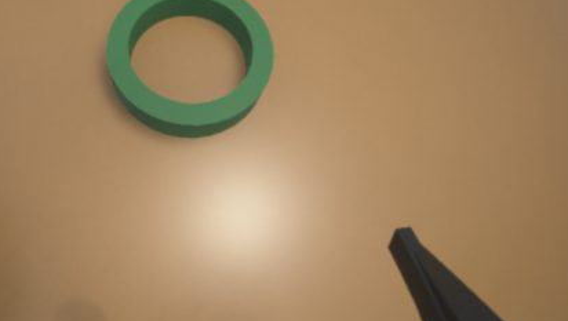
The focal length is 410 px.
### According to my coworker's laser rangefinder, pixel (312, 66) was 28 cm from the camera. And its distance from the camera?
28 cm.

